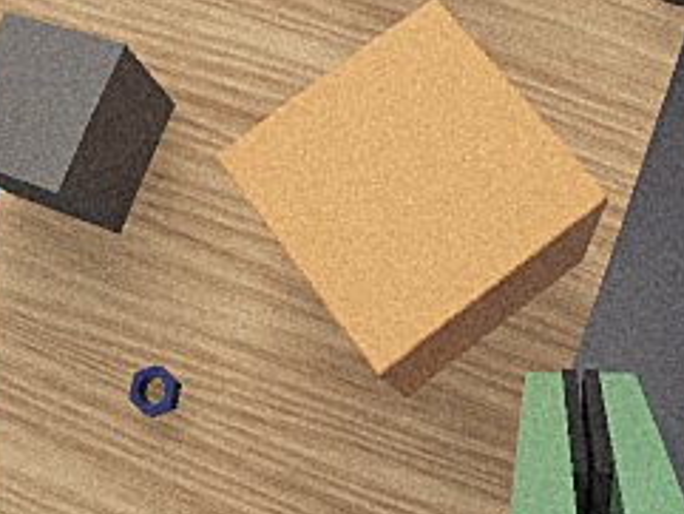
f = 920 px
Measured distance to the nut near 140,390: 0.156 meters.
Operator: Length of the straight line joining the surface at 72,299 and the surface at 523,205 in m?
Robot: 0.089
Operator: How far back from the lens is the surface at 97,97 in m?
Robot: 0.144
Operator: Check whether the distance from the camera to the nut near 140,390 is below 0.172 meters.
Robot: yes
